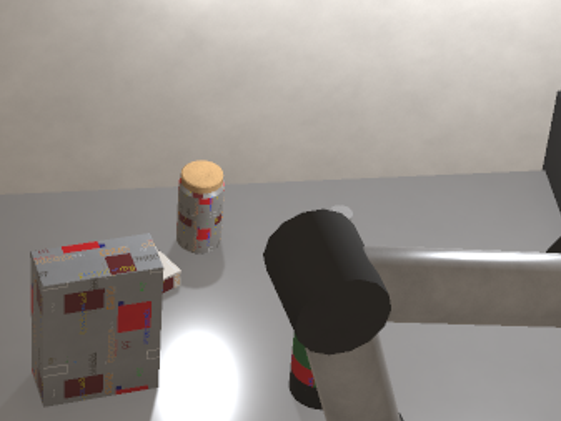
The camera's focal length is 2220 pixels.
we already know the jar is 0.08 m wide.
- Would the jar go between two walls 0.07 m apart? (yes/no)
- No.
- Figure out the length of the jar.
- Around 0.18 m.
